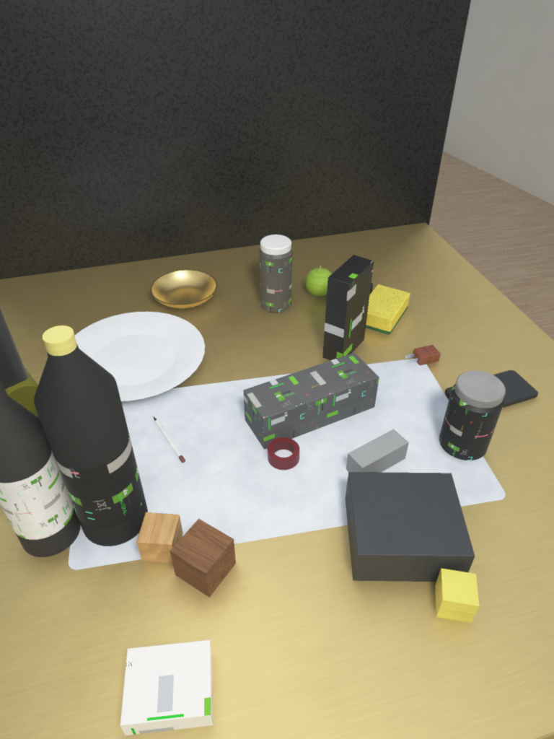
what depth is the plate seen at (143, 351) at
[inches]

approx. 41 inches

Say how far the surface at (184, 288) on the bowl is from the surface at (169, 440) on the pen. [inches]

approx. 17.5 inches

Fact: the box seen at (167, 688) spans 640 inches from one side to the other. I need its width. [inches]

Roughly 3.6 inches. The 640 inches figure must have the wrong number or unit.

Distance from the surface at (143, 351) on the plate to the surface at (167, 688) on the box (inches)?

approx. 23.8 inches

